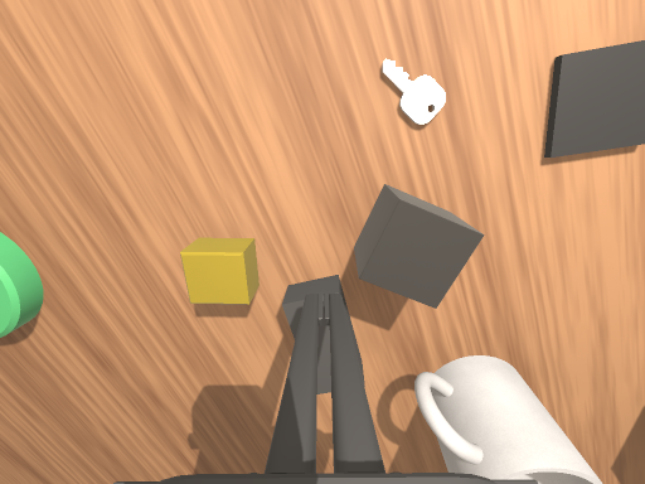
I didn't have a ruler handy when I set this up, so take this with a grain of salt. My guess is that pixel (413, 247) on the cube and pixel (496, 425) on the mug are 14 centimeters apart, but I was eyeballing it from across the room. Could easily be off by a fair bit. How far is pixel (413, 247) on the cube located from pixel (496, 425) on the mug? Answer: 12.3 centimeters
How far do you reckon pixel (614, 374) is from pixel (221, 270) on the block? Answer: 29.8 centimeters
